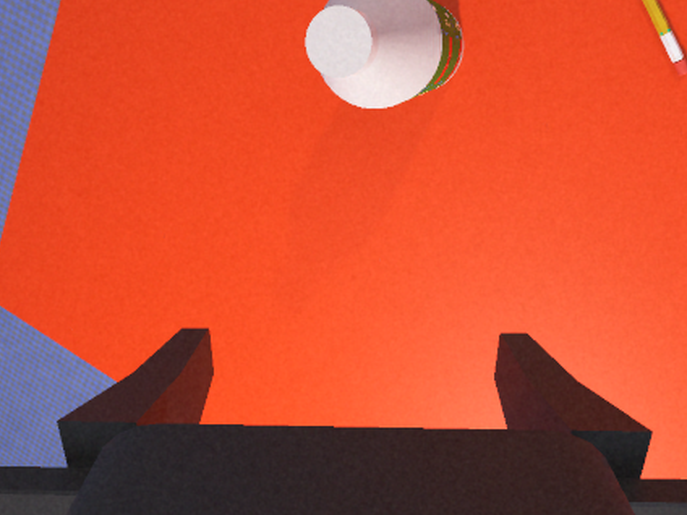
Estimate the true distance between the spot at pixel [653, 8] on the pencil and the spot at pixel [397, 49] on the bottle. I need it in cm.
about 22.5 cm

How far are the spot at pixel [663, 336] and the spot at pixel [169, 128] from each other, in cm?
about 45.6 cm

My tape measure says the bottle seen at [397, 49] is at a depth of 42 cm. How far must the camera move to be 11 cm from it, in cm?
31 cm

